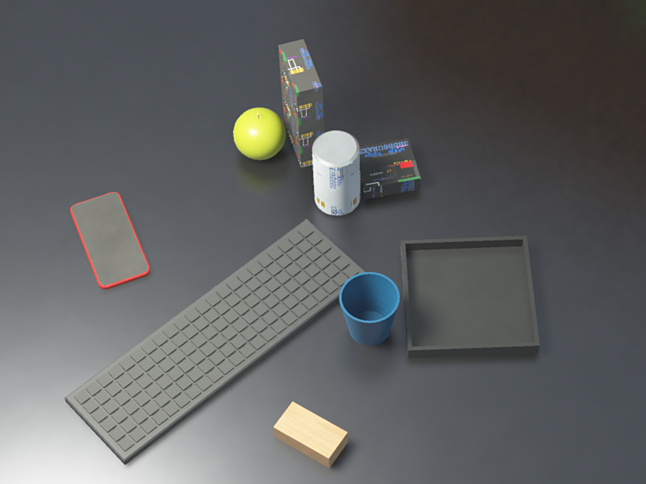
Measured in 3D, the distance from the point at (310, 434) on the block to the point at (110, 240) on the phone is 1.4 ft.
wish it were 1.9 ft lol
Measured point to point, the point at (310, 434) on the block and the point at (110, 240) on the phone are 1.4 ft apart.
